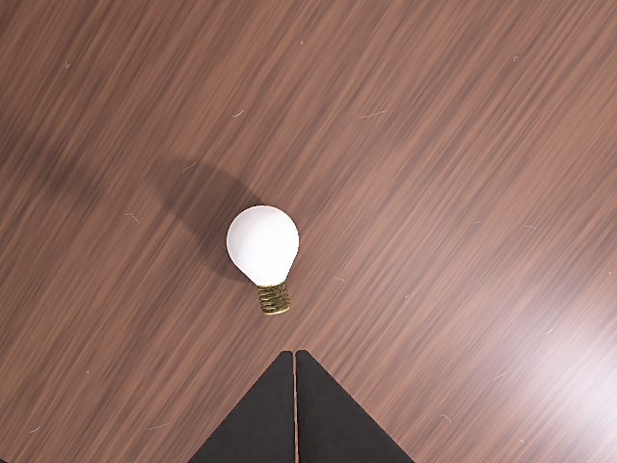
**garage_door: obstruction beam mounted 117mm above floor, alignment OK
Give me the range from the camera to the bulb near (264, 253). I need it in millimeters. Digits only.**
143

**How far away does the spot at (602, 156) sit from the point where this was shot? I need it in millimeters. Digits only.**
174

